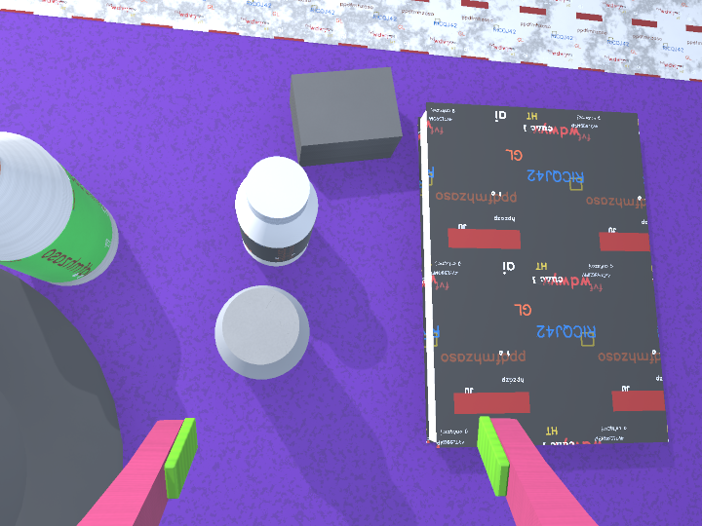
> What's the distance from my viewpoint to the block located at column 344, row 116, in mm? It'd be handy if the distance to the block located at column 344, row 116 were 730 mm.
352 mm
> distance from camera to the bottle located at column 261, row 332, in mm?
233 mm
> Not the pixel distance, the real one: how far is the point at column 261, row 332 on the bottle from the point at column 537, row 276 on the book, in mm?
201 mm
